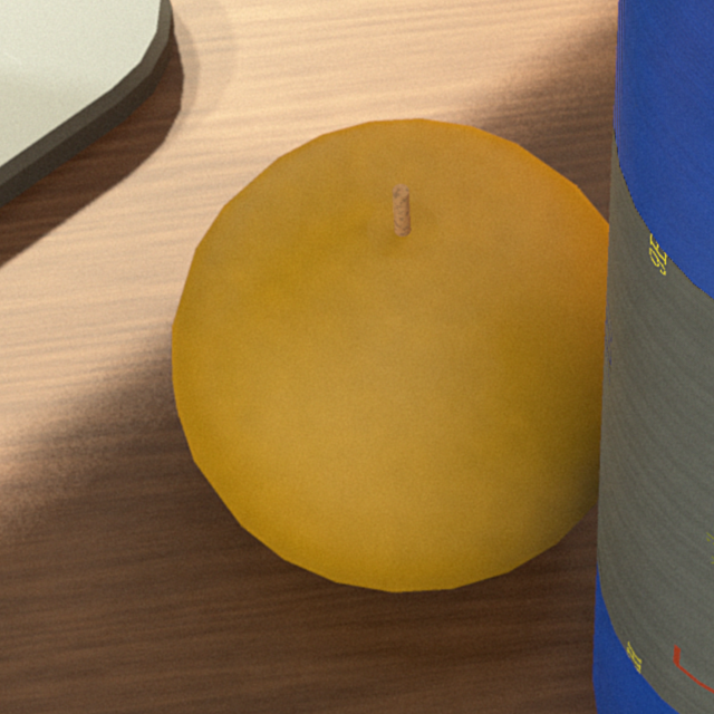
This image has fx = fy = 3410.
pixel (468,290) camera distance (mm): 514
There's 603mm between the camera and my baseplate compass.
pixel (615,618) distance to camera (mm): 510
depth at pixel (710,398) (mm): 431
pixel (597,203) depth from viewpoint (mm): 605
